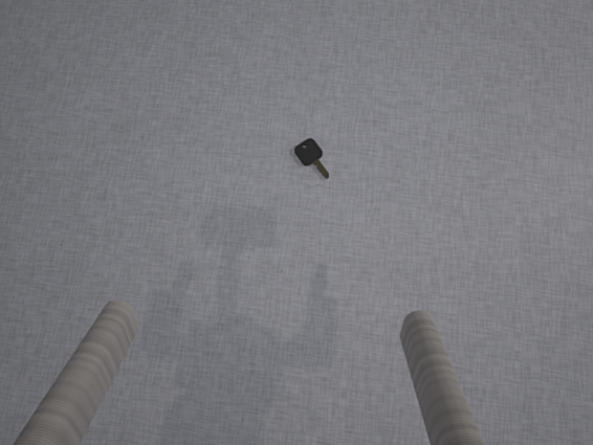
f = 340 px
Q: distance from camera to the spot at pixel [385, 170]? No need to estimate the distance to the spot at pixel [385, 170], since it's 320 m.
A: About 322 millimetres, going by the photo. Is 320 m a typo?
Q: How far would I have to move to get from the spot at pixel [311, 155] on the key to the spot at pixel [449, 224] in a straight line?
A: About 142 millimetres.
